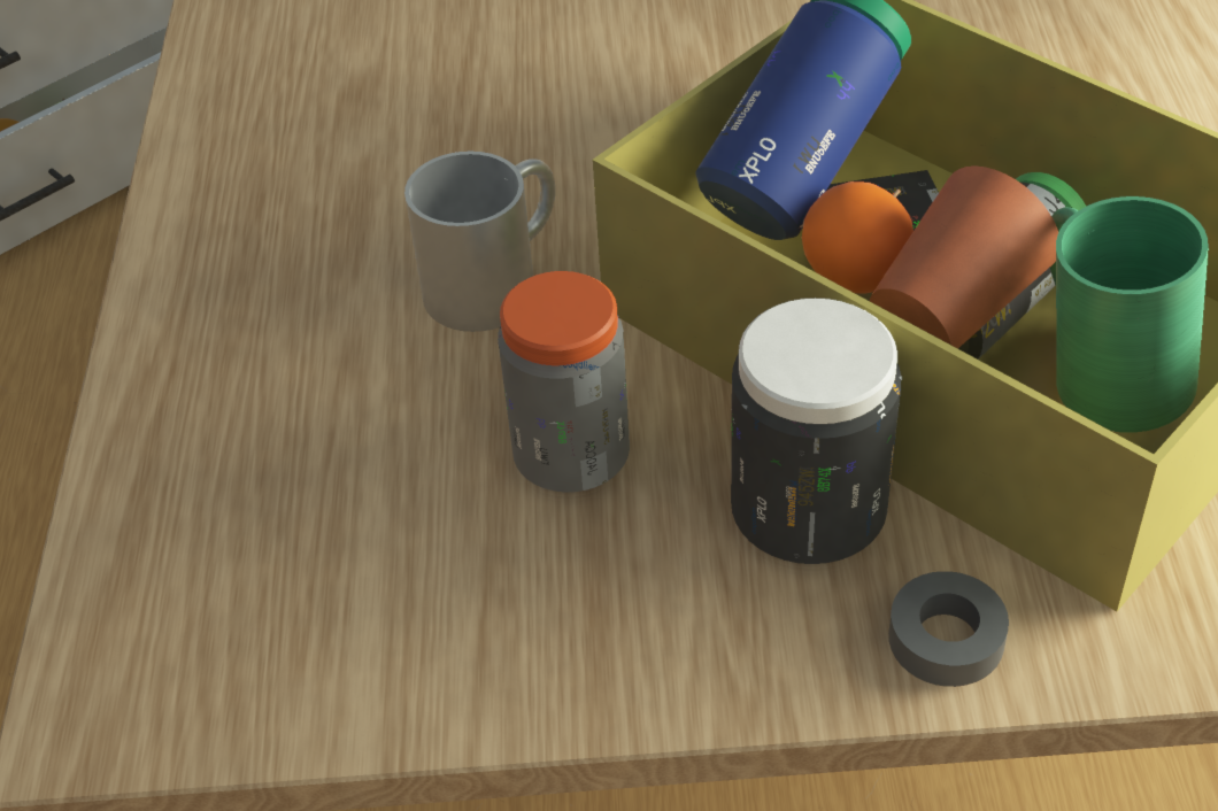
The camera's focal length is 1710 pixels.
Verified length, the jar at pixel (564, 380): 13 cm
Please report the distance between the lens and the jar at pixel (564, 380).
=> The depth is 94 cm.
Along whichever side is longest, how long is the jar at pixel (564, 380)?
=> 13 cm end to end.
